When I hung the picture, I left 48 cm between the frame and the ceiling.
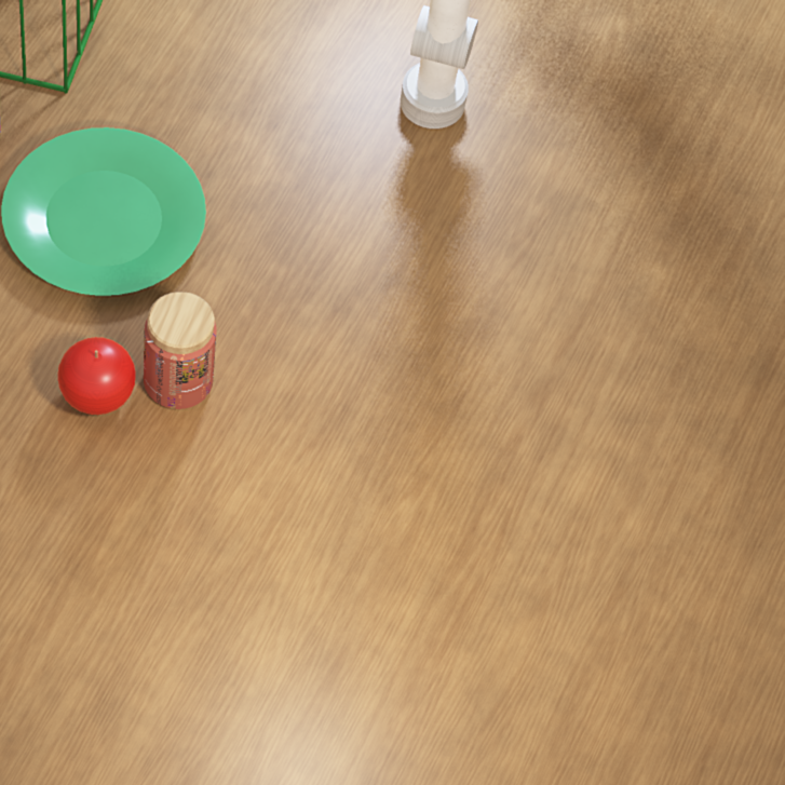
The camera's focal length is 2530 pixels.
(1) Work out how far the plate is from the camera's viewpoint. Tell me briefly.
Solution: It's 260 cm away.
